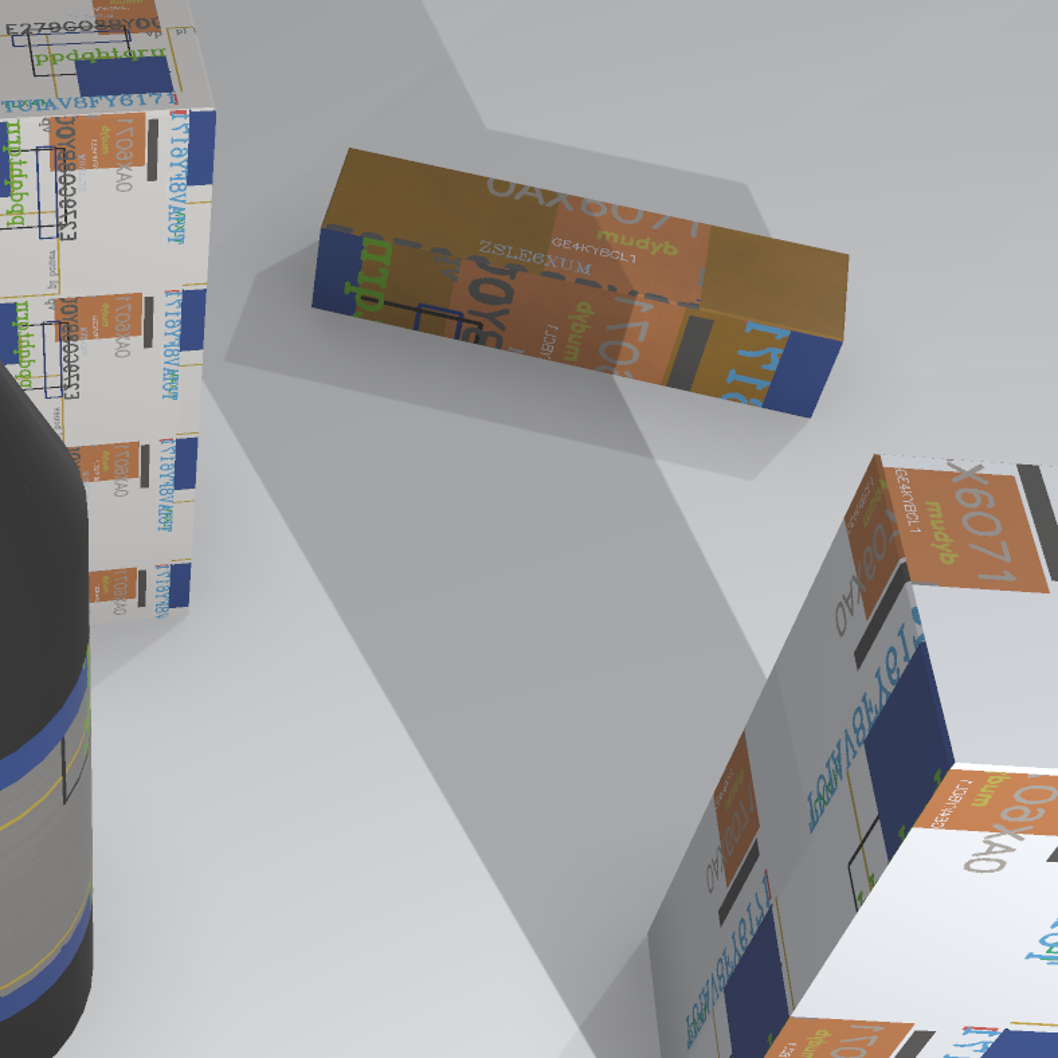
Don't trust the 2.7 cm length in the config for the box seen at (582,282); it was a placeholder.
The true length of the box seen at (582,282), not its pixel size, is 17.8 cm.
